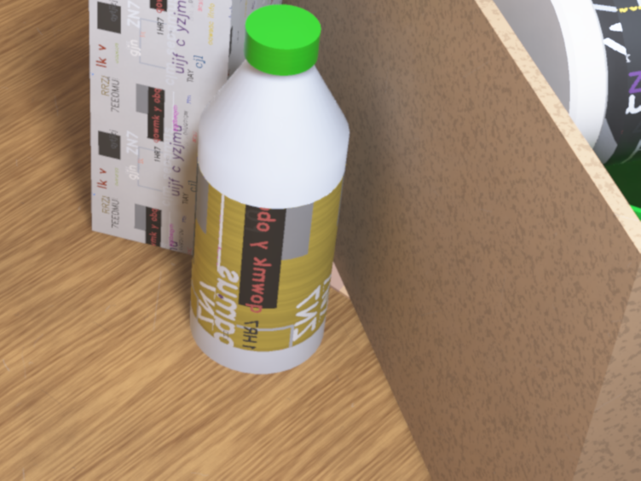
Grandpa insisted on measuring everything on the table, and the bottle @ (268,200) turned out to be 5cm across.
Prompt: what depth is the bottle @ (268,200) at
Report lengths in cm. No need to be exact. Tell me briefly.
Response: The camera is separated from the bottle @ (268,200) by 53cm.

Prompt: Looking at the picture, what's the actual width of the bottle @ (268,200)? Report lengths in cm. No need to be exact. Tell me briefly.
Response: Measured across, the bottle @ (268,200) comes to 5cm.

